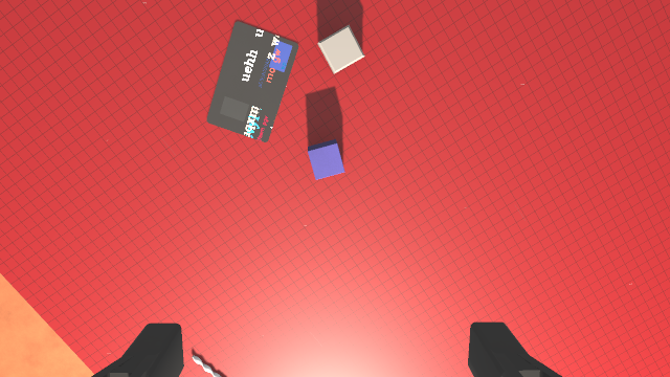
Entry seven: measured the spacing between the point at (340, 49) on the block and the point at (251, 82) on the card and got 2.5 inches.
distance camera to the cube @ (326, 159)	11.8 inches
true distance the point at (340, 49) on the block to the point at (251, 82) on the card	2.5 inches
